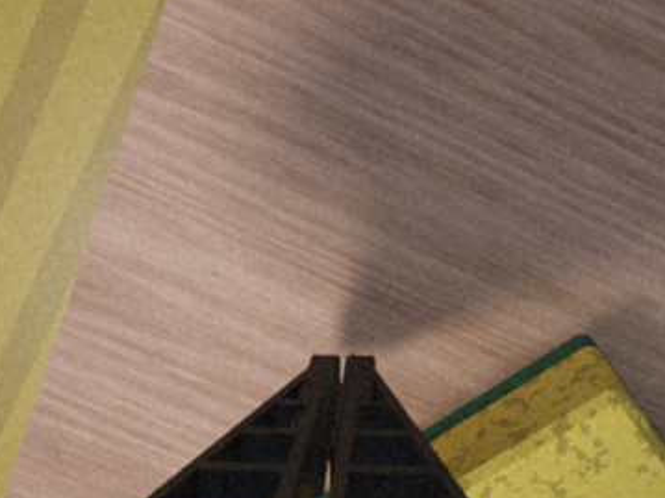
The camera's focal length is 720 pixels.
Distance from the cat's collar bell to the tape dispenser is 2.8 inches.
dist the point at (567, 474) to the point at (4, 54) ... 5.7 inches
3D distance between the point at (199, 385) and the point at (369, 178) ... 2.6 inches
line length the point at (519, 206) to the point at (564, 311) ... 1.1 inches
